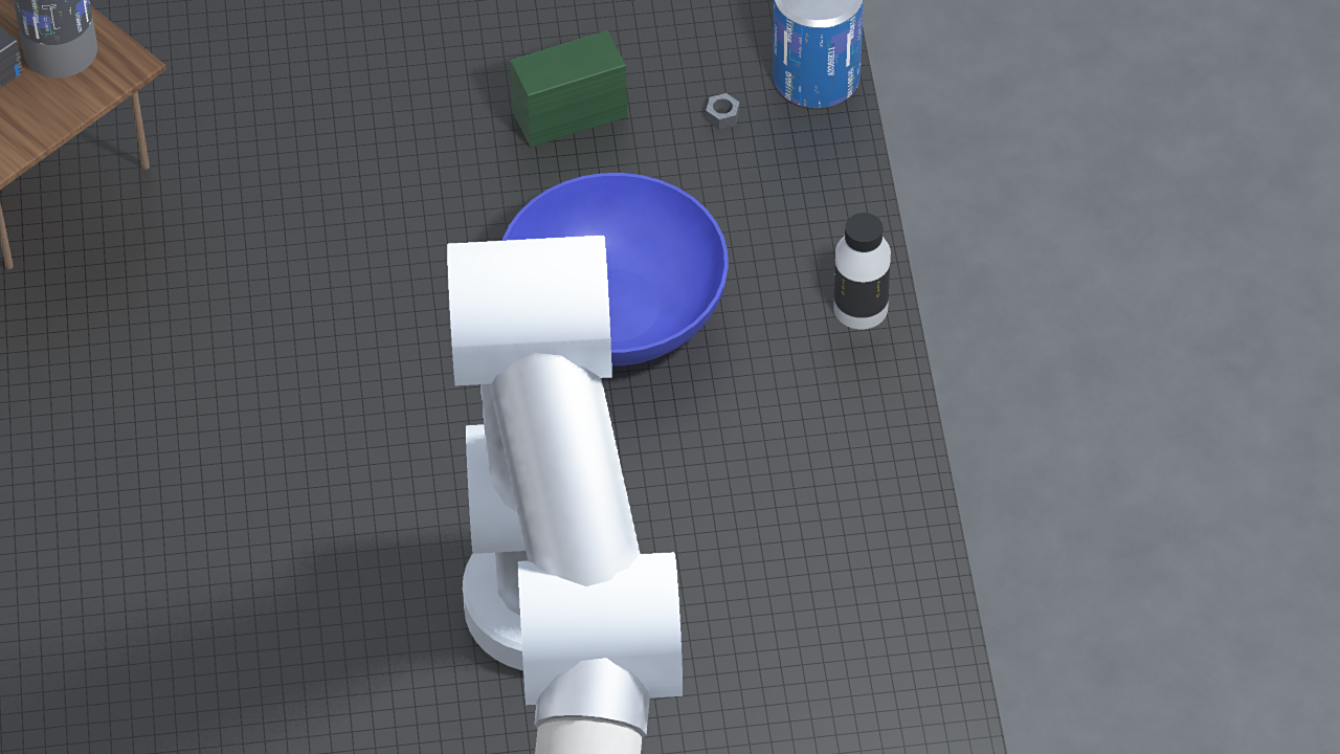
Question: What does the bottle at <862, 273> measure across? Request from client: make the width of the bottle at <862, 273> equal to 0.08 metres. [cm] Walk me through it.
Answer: Depth ≈ 353.9 cm
Endpoints: (834, 269), (889, 272)
Size in the image = √((889 − 834)² + (272 − 269)²) = 55 px
Focal length ≈ 4430 px
Real size = depth × size in the image / focal length = 353.9 × 55 / 4430 = 4.4 cm
